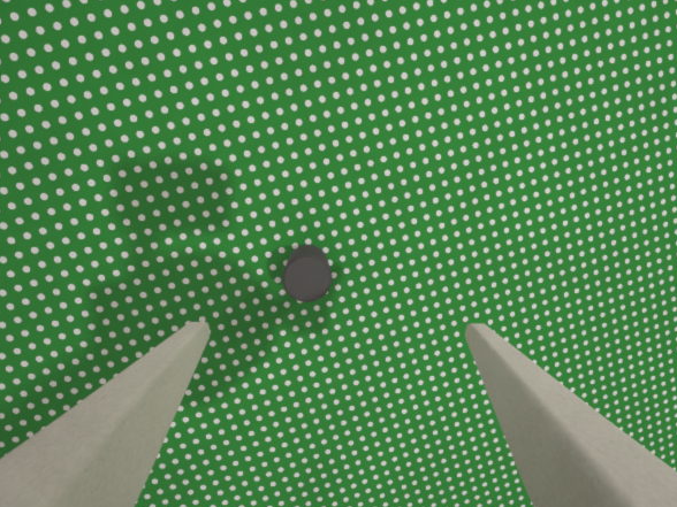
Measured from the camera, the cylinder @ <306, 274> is 15.8 centimetres away.
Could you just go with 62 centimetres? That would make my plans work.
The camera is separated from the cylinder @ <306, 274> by 15.8 centimetres.
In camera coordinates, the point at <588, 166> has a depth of 20.4 centimetres.
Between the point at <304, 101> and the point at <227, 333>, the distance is 16 centimetres.
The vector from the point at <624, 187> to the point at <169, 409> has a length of 30.3 centimetres.
